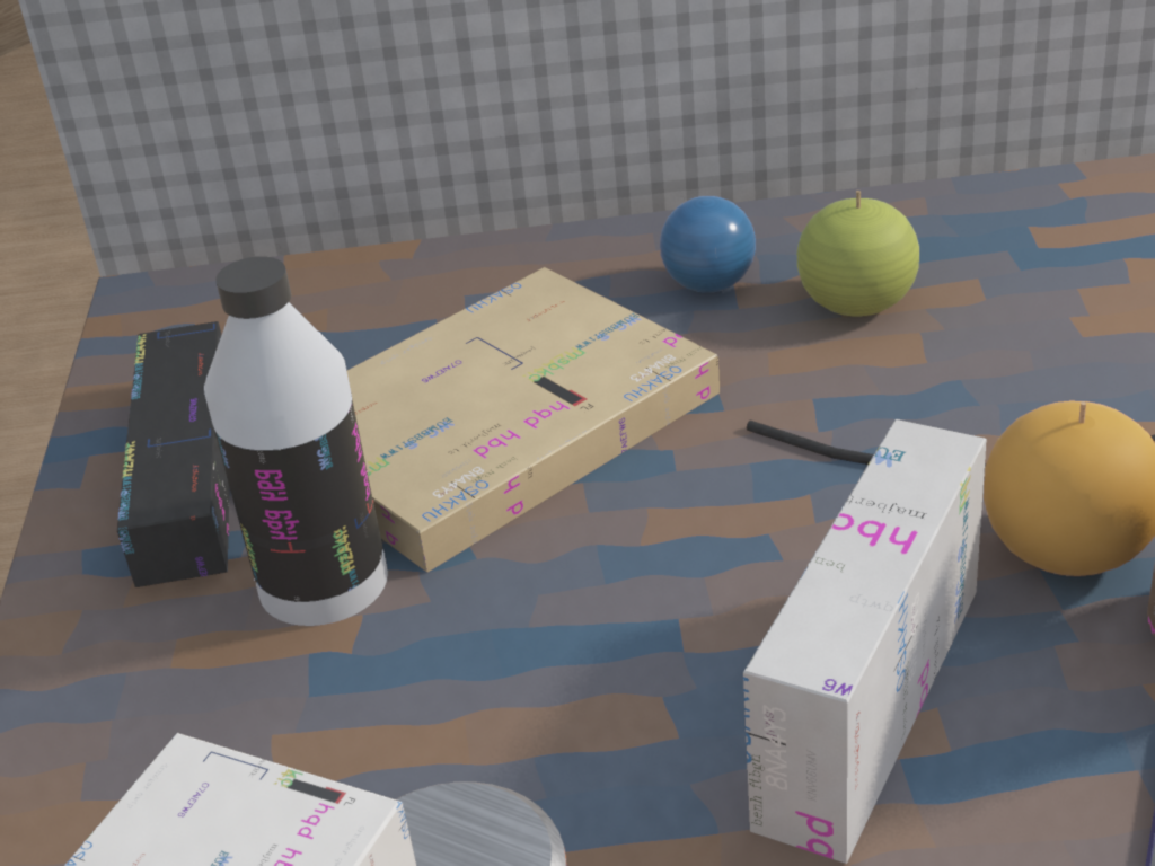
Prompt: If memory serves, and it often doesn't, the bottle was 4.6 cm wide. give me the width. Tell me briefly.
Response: The width of the bottle is 6.1 cm.

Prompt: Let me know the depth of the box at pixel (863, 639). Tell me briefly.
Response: In camera coordinates, the box at pixel (863, 639) has a depth of 62.3 cm.

